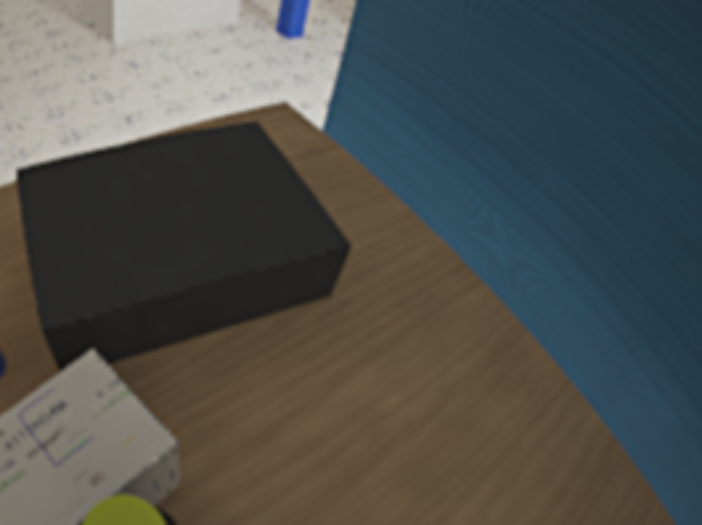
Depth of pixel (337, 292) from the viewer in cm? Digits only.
40

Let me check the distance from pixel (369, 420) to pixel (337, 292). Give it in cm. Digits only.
11.3

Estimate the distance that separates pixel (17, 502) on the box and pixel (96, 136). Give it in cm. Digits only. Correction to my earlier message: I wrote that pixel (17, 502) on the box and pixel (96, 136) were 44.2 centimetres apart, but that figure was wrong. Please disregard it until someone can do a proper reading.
183.5

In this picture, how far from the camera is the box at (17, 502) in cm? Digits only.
15.8

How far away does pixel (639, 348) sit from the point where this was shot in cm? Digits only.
44.1

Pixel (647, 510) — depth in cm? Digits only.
34.9

